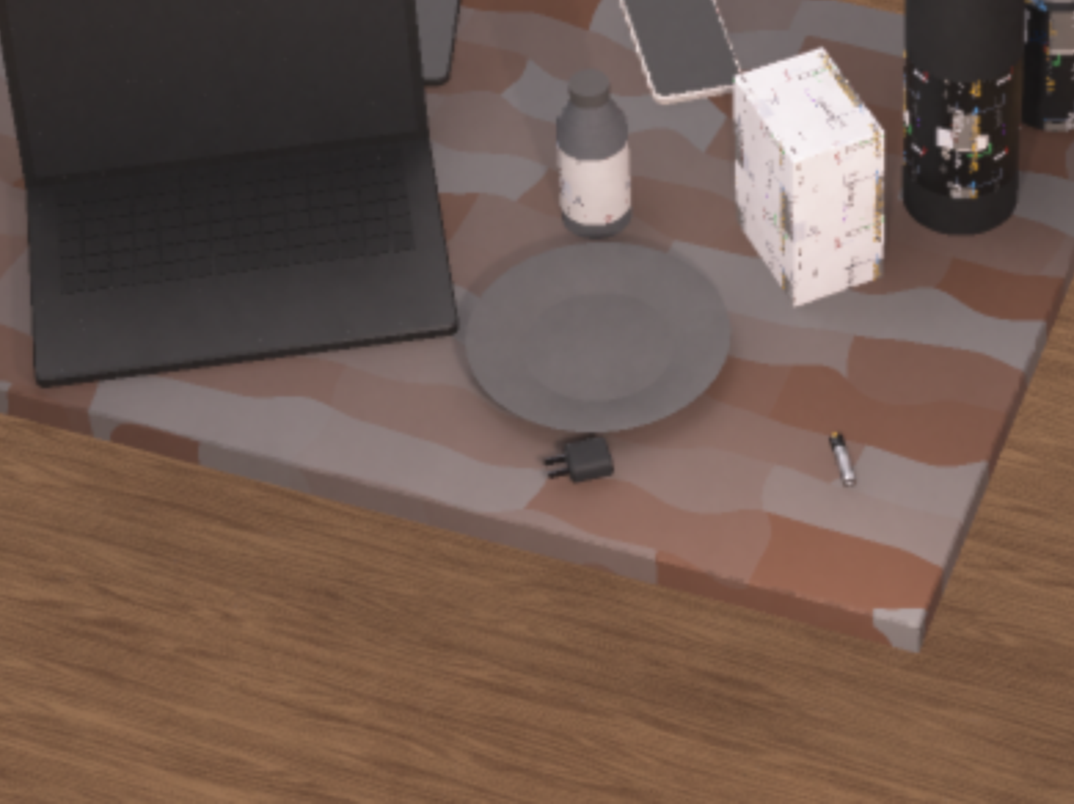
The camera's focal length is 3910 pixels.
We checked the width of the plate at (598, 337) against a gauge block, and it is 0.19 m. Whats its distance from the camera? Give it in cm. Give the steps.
Real span = 19.0 cm (given)
Edges: (466, 337), (728, 337)
Span in pixels = 728 − 466 = 262 px
Distance = focal length × real span ÷ span in pixels = 3910 × 19.0 ÷ 262 = 283.5 cm
